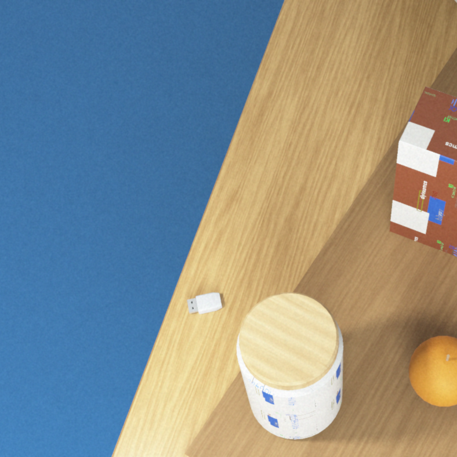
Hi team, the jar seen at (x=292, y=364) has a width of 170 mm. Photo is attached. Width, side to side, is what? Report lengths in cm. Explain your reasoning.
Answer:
Actual span = 17.0 cm (from the question)
No estimate is needed, so the answer is 17.0 cm.
